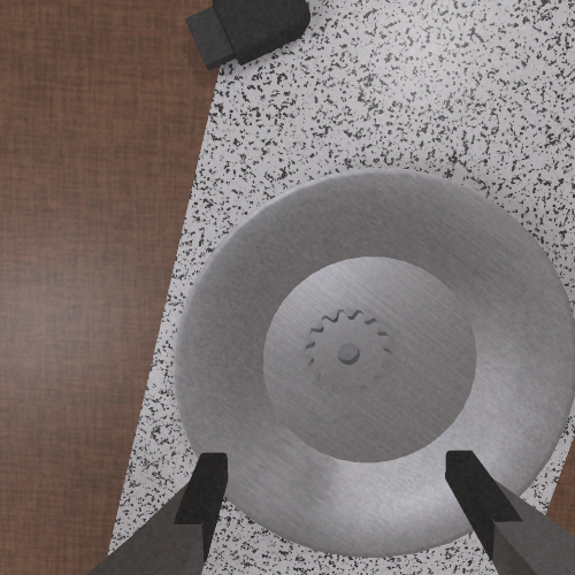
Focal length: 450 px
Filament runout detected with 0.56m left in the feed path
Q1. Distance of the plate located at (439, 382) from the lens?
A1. approx. 0.24m

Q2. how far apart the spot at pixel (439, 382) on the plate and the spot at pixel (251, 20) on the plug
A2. approx. 0.21m

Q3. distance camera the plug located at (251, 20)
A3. approx. 0.2m

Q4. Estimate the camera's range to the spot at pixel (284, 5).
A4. approx. 0.2m

